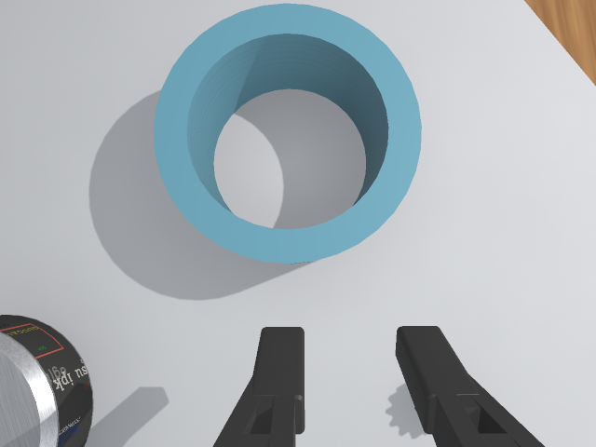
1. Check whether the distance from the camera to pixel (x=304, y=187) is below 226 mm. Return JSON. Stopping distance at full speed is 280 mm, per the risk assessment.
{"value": true}
